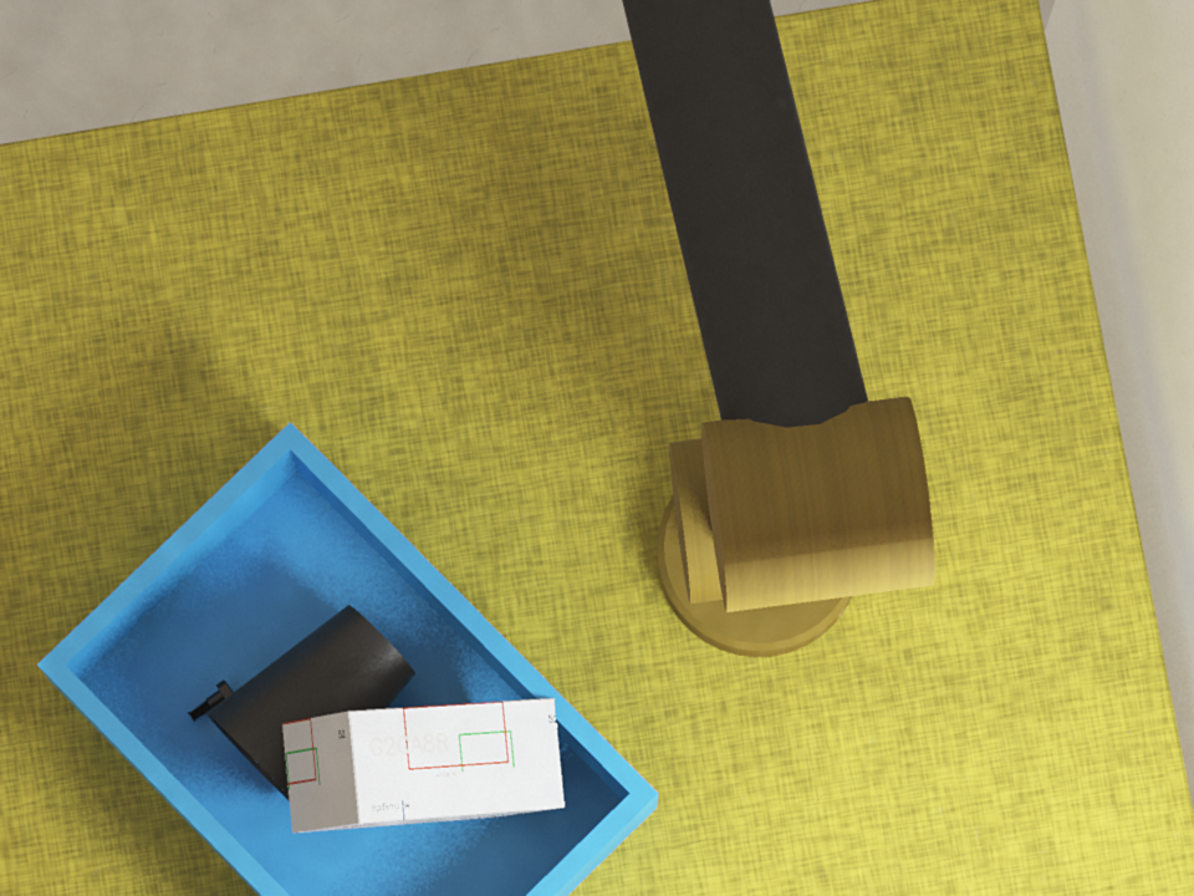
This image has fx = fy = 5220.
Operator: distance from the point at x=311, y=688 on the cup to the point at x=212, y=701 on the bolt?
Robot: About 0.3 ft.
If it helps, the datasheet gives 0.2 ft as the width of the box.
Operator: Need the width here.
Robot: 0.2 ft.
